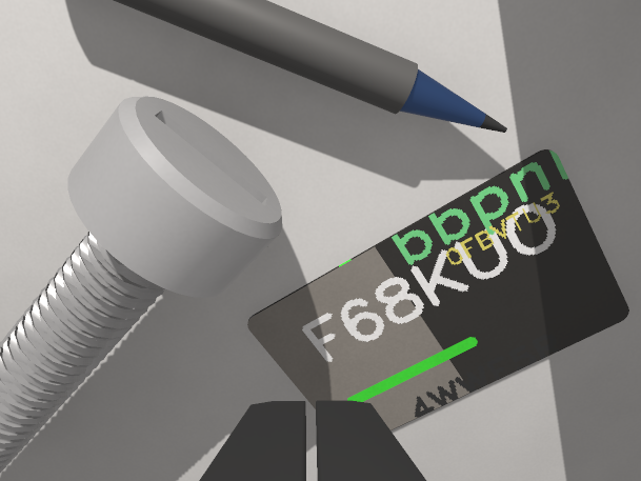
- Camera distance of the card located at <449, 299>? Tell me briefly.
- Estimated at 5.2 inches.
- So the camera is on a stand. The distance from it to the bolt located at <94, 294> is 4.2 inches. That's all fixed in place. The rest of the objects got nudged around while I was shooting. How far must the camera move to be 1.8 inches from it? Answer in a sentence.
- Going by the figure you gave, it's 2.4 inches.
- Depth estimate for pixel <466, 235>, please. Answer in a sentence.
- It's 5.4 inches away.
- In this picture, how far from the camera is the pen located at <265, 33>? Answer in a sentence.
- The camera is 4.1 inches from the pen located at <265, 33>.
